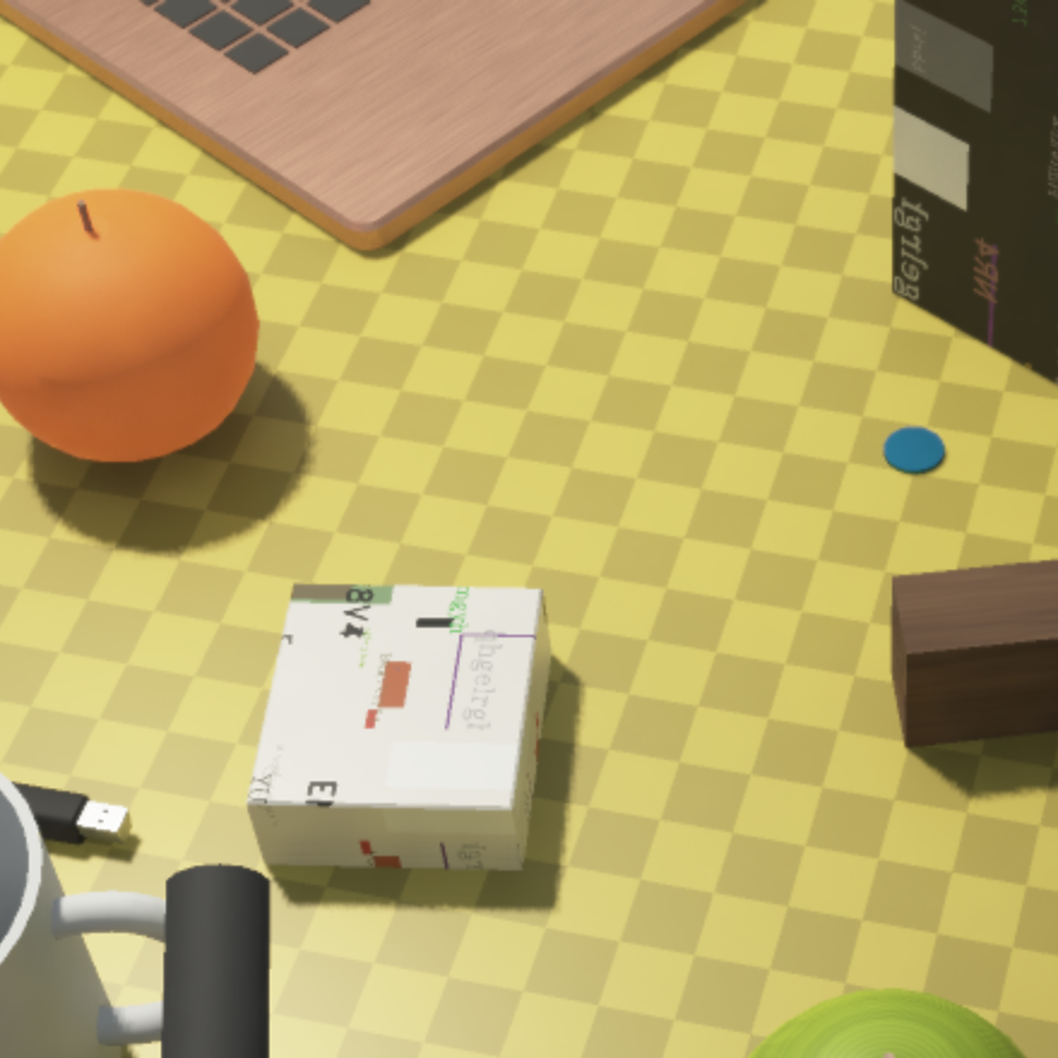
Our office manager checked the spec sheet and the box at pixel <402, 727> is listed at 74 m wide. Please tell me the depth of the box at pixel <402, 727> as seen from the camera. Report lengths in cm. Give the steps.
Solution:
74 m can't be right, so I'll go by the picture.
Physical size ≈ 7.4 cm
Opposite edges: (265, 723), (539, 729)
Apparent size = √((539 - 265)² + (729 - 723)²) = 274 px
Focal length ≈ 2680 px
Distance from the camera = focal length × physical size / apparent size = 2680 × 7.4 / 274 = 72.4 cm
